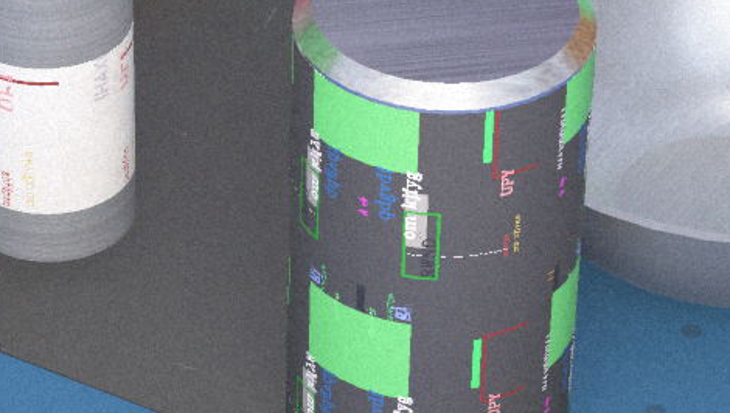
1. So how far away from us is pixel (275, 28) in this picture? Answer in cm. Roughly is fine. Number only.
103
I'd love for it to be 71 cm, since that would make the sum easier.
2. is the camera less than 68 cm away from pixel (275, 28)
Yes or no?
No
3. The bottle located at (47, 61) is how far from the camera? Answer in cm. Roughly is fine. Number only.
90
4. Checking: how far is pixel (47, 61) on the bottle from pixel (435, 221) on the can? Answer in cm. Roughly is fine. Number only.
14
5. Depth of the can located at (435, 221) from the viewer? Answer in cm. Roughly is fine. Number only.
81
